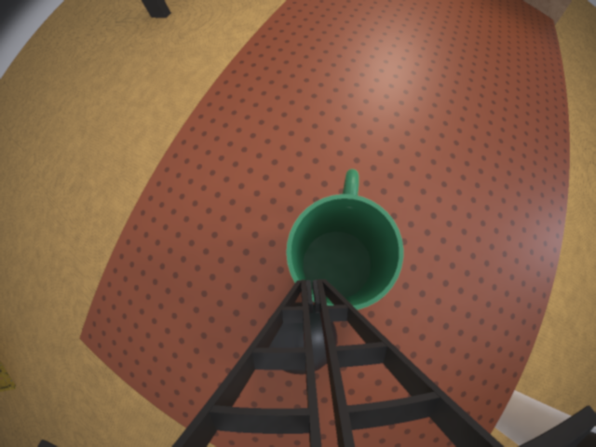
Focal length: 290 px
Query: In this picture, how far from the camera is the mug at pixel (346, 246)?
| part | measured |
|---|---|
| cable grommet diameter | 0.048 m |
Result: 0.287 m.
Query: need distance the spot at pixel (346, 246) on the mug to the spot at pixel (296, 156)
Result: 0.115 m.
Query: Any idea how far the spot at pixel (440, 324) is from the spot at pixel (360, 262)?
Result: 0.111 m.
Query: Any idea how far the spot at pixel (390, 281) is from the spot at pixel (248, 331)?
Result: 0.173 m.
